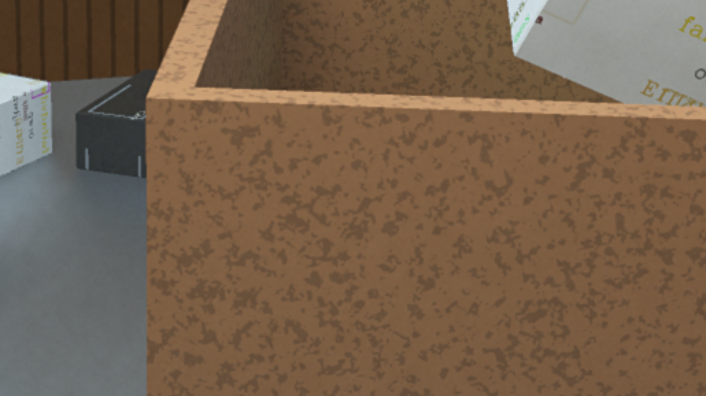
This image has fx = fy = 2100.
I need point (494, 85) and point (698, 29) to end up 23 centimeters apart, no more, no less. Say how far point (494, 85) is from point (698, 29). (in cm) 26 centimeters
